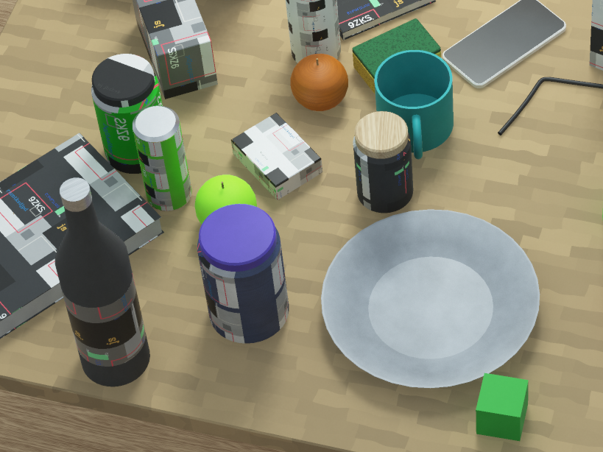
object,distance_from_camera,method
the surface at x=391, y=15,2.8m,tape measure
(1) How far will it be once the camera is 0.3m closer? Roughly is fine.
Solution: Going by the figure you gave, it's 2.5m.
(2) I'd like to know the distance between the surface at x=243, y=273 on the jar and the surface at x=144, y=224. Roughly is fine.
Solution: I get 0.2m.
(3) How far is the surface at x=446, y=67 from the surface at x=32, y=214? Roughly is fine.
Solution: I get 0.5m.
